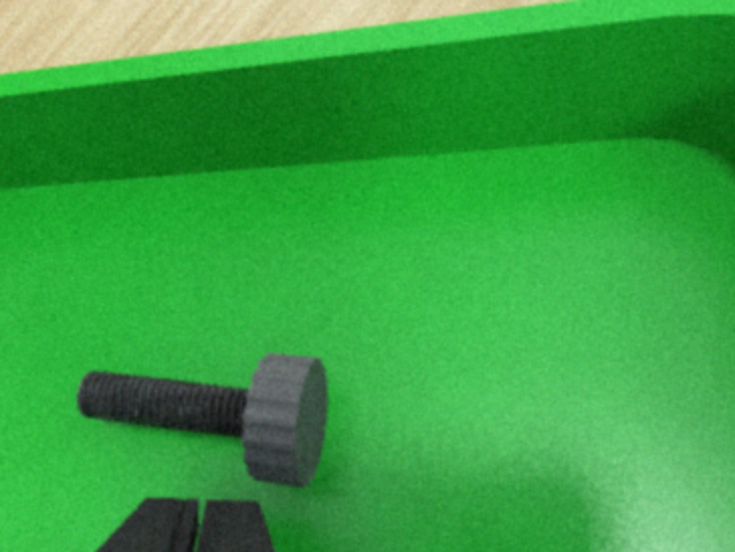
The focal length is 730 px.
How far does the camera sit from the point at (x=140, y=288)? I'd estimate 0.131 m.
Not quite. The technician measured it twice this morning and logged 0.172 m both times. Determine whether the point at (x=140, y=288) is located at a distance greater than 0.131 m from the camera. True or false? True
